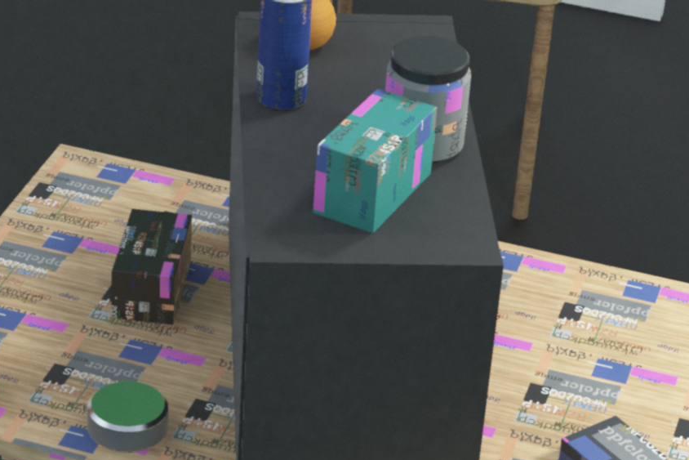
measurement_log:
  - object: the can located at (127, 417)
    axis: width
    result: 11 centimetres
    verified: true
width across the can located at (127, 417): 11 centimetres
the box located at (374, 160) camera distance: 281 centimetres
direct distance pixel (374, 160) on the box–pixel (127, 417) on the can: 53 centimetres
